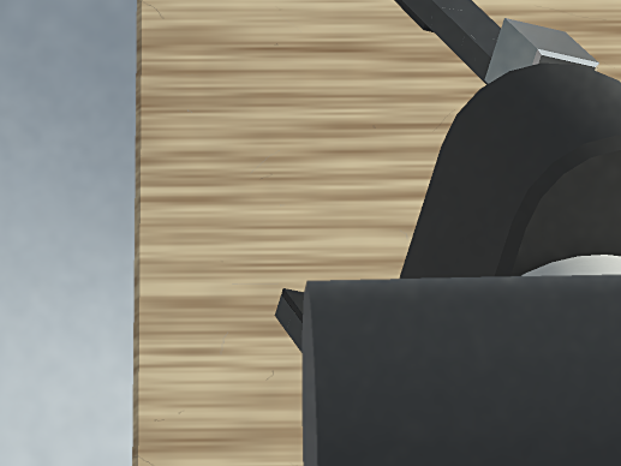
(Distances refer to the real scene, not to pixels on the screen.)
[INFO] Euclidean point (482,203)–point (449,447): 300 mm.
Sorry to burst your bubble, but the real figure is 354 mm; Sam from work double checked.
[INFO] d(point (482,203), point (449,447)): 354 mm.
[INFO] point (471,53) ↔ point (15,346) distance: 1647 mm.
